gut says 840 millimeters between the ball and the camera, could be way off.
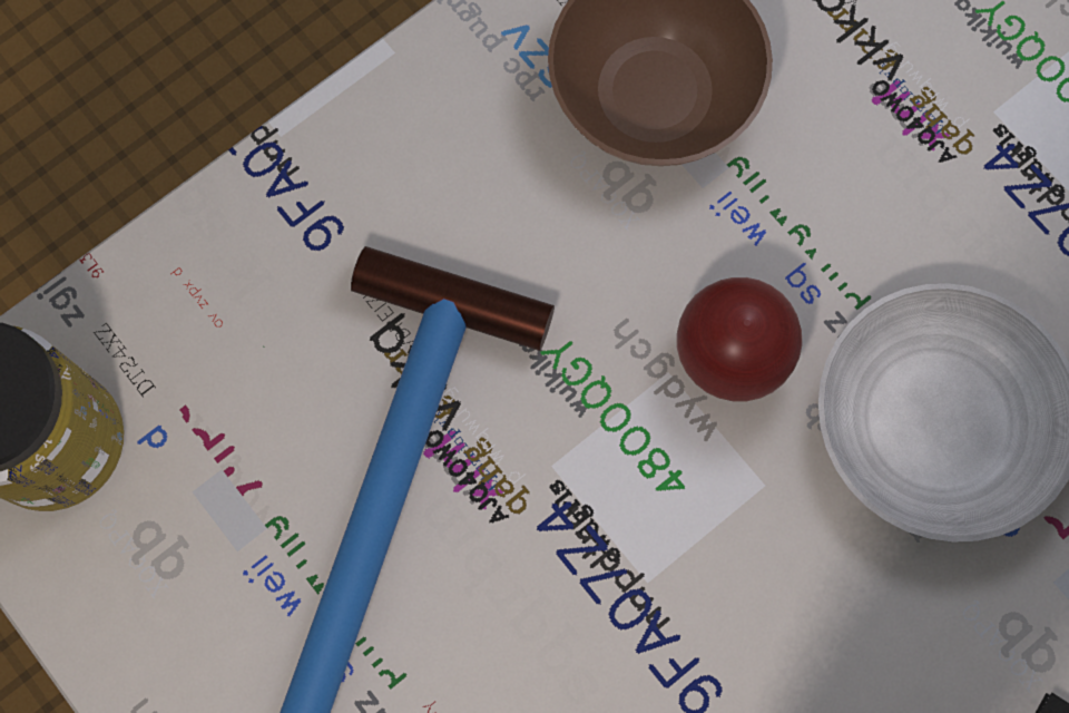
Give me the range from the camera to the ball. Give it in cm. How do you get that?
Real size ≈ 6.4 cm
Edges: (677, 339), (801, 339)
Apparent size = 801 − 677 = 124 px
Focal length ≈ 1500 px
Depth = focal length × real size / apparent size = 1500 × 6.4 / 124 = 77.4 cm
